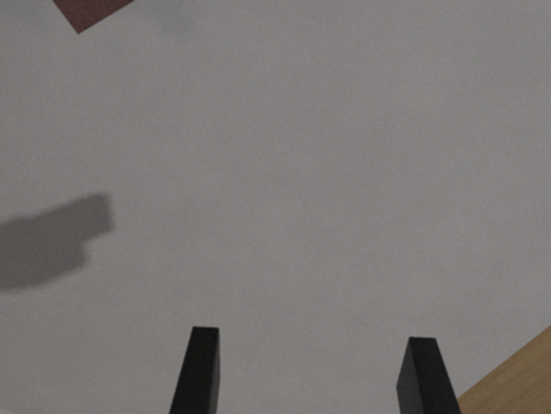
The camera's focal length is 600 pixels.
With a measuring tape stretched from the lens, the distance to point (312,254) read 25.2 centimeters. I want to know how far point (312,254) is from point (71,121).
10.8 centimeters
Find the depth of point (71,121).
21.9 centimeters
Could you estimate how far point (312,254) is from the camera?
25.2 centimeters
